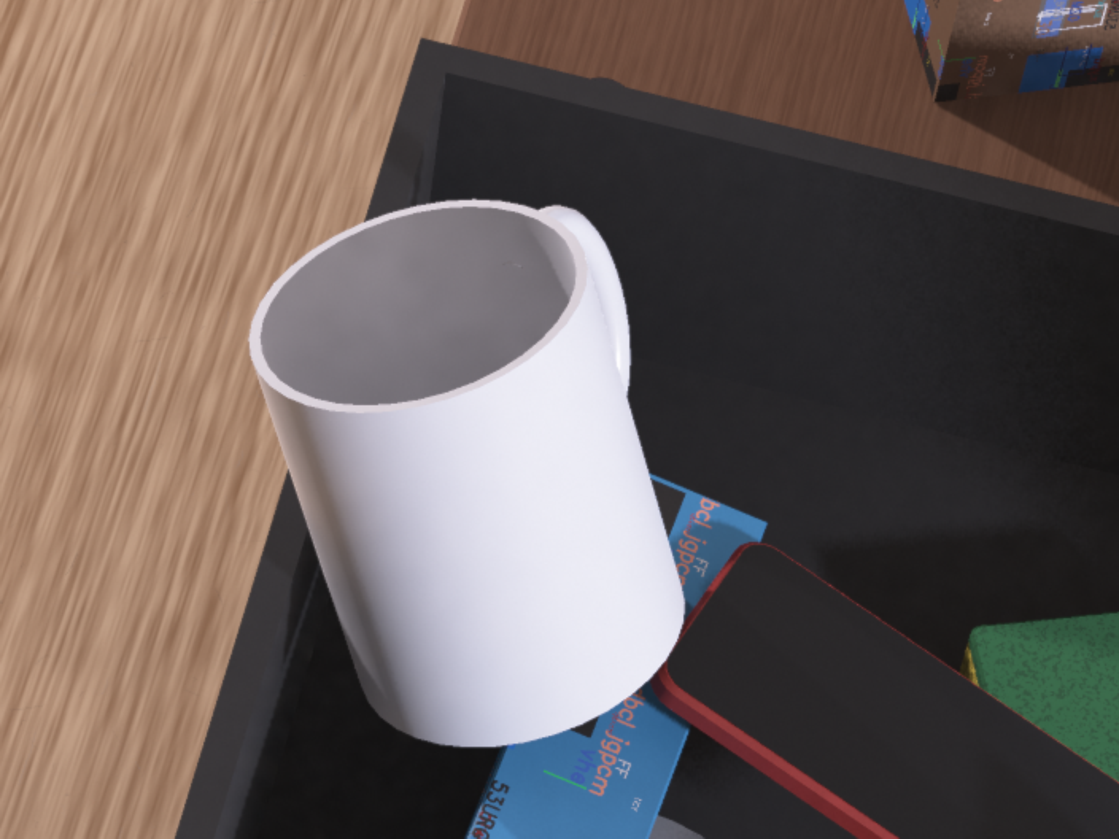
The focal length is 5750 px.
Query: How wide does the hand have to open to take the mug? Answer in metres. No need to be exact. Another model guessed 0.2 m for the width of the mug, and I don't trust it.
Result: 0.1 m
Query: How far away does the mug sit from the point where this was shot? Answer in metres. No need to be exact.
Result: 1.5 m
